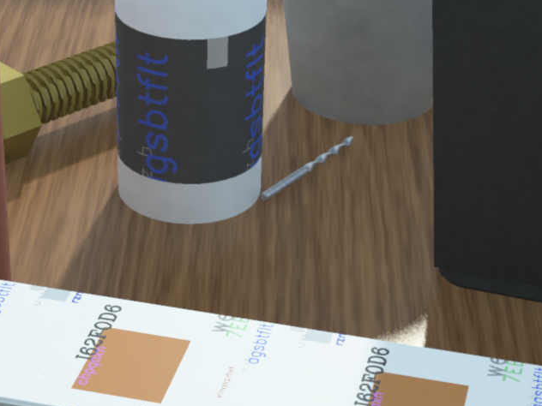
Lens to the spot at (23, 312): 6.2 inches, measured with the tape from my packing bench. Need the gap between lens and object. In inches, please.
6.2
